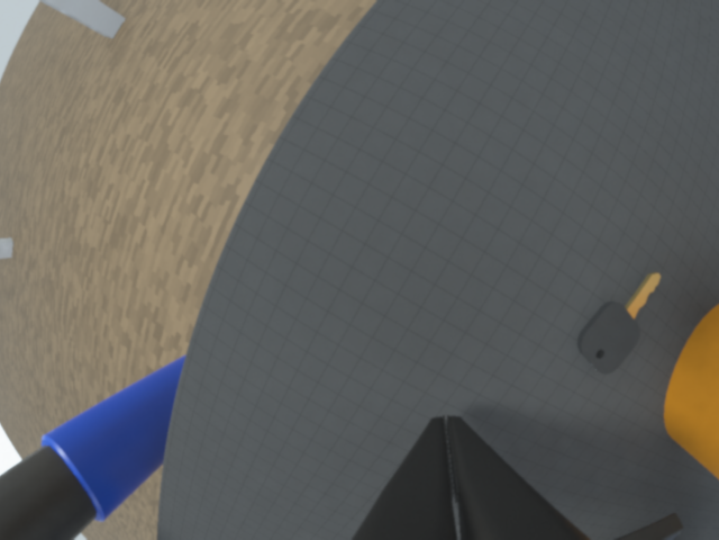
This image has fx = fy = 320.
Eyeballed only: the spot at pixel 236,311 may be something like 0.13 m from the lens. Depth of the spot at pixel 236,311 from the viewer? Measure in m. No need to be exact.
0.12 m
